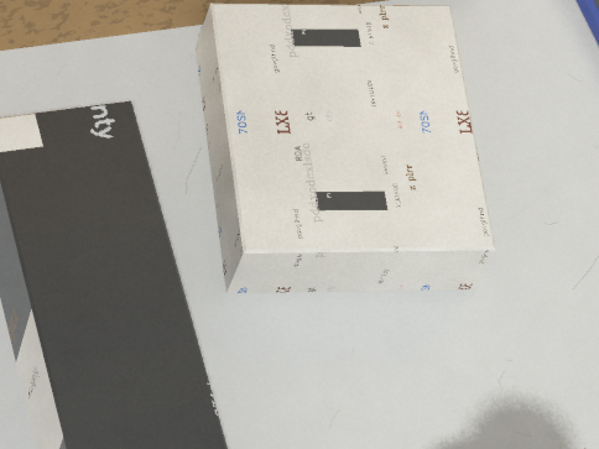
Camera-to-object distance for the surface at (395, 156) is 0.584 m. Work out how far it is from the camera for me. 0.584 m.
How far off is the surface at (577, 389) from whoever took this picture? ~0.589 m.
